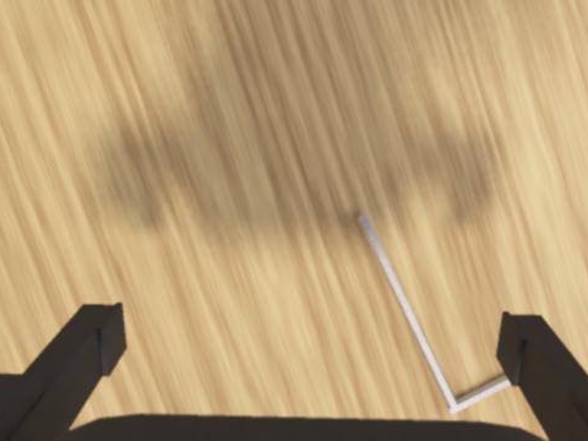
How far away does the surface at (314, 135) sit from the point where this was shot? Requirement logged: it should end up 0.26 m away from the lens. about 0.204 m
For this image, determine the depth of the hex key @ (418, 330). about 0.204 m
